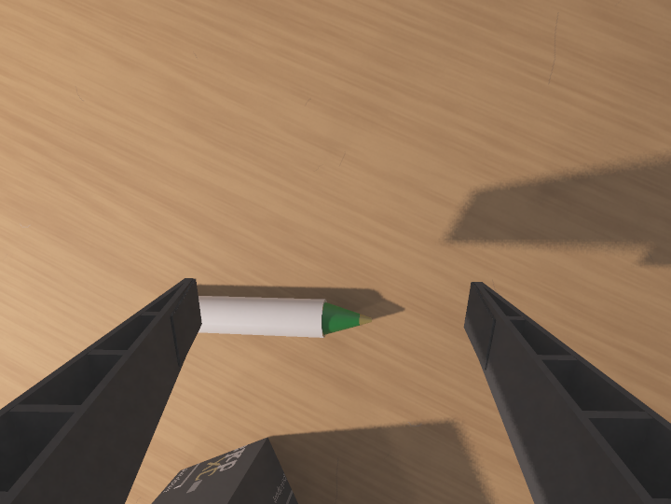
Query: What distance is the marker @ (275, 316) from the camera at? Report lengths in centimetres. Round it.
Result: Roughly 17 cm.
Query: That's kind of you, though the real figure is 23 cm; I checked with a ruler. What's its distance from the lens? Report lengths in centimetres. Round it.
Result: 23 cm.
